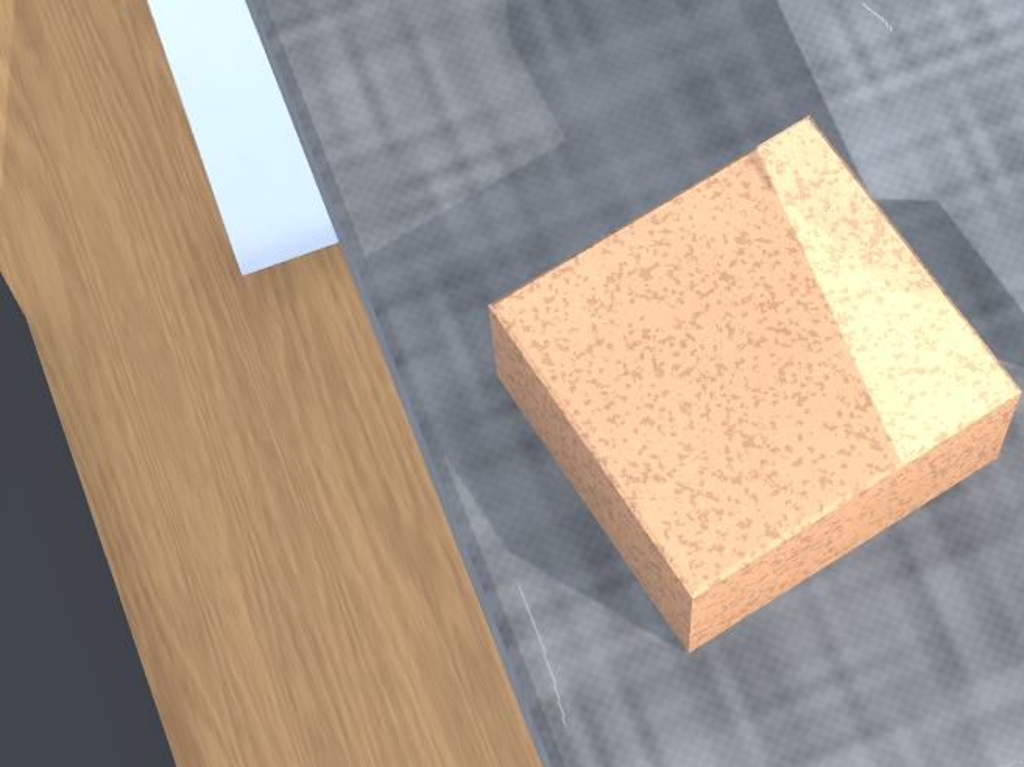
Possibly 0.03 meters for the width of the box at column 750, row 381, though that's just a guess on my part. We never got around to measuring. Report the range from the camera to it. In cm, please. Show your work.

Real size ≈ 6.9 cm
Endpoints: (575, 487), (924, 266)
Size in pixels = sqrt((924 - 575)^2 + (487 - 266)^2) = 413 px
Focal length ≈ 2500 px
Distance from the camera = focal length * real size / size in pixels = 2500 * 6.9 / 413 = 41.8 cm
